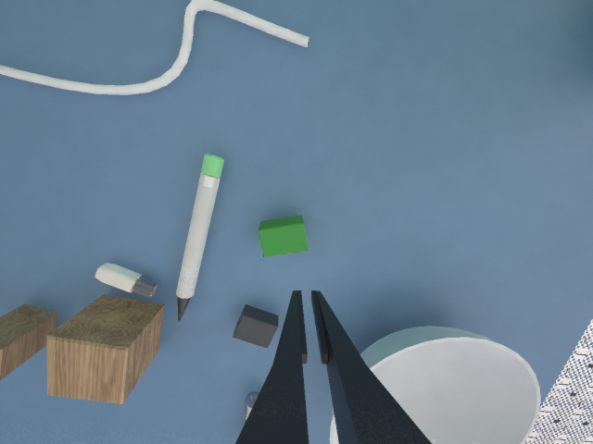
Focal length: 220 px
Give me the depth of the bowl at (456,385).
about 23.3 cm
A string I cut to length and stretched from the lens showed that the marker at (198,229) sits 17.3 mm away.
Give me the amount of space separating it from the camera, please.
I think there's been a mix-up: it looks like 17.3 cm, not 17.3 mm.
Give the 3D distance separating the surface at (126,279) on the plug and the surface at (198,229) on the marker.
about 7.5 cm
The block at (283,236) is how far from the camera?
about 16.4 cm
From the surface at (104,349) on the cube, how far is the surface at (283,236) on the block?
about 14.3 cm
